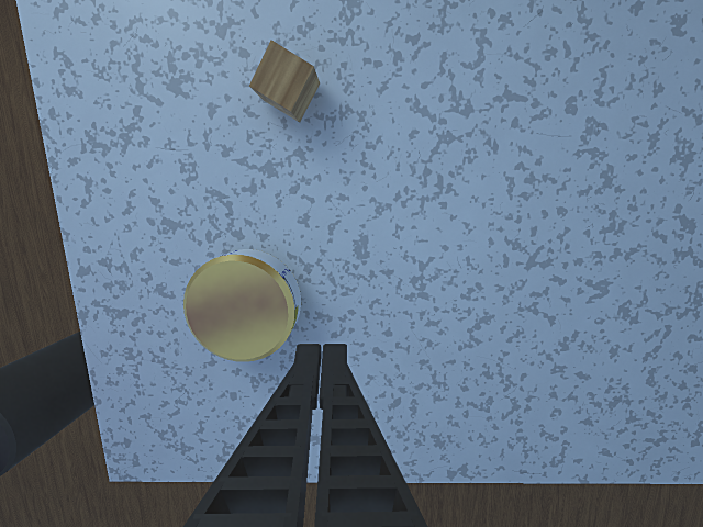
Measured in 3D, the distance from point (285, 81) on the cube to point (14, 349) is 140.8 centimeters.
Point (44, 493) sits 116.4 centimeters from the camera.
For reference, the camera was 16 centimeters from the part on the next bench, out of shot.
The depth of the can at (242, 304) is 24.1 centimeters.
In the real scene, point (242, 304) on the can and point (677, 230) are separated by 34 centimeters, point to point.
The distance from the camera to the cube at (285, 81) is 21.4 centimeters.
